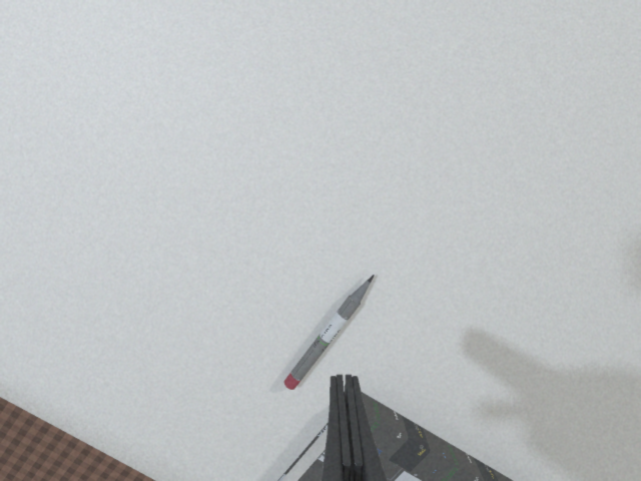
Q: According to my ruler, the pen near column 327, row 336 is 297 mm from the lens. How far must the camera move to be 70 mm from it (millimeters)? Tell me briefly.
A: It works out to 227 mm.
